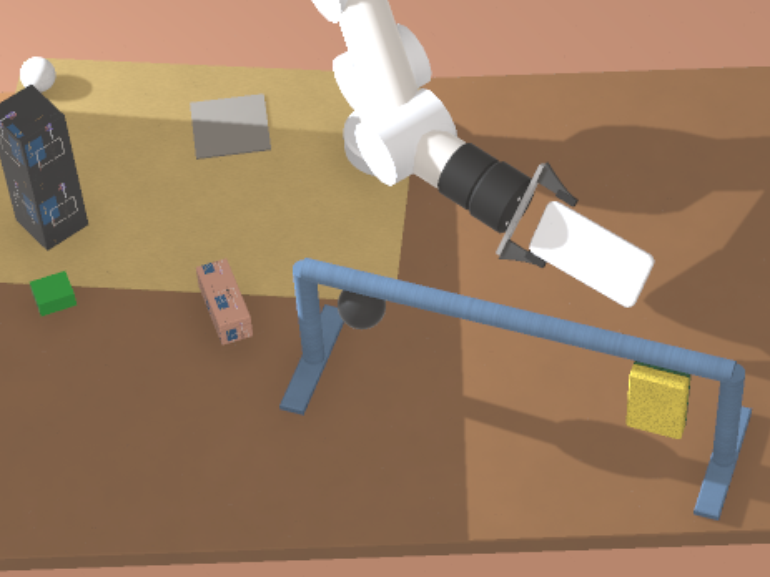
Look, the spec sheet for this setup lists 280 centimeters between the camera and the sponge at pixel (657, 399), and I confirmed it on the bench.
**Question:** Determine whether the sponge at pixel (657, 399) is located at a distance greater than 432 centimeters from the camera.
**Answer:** No.

